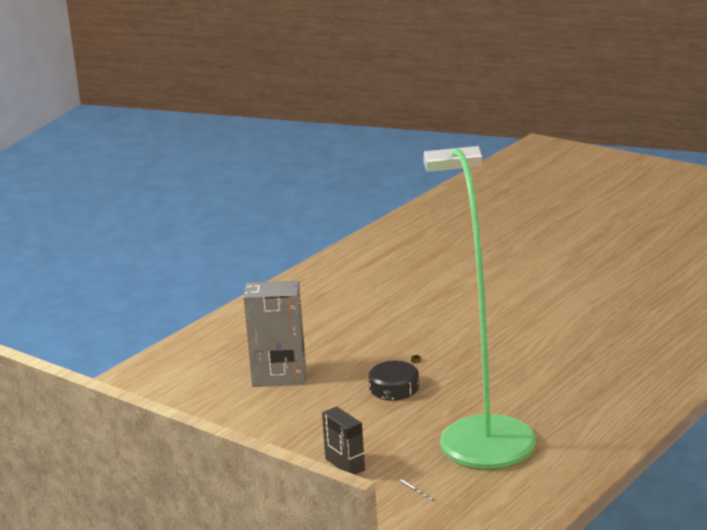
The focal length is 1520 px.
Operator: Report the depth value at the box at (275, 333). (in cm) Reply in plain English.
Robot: Relative to the camera, the box at (275, 333) sits at a depth of 258 cm.
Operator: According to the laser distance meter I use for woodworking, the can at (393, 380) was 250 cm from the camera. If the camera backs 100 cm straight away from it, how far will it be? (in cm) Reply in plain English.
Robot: That comes to 350 cm.
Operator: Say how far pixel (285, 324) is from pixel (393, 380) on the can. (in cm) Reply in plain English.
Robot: Measured in 3D, the distance from pixel (393, 380) on the can to pixel (285, 324) is 20 cm.
